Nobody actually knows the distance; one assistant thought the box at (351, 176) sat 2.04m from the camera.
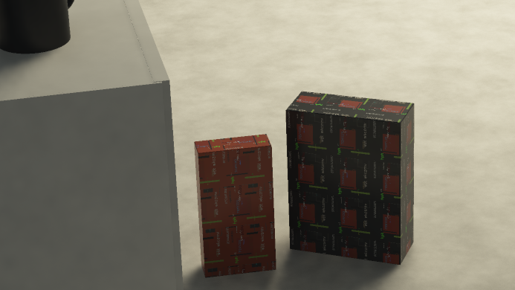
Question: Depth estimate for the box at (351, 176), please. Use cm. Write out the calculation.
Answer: Real size ≈ 16.8 cm
Opposite edges: (288, 177), (413, 178)
Size in the image = √((413 - 288)² + (178 - 177)²) = 125 px
Focal length ≈ 1620 px
Depth = focal length · real size / size in the image = 1620 · 16.8 / 125 = 217.7 cm
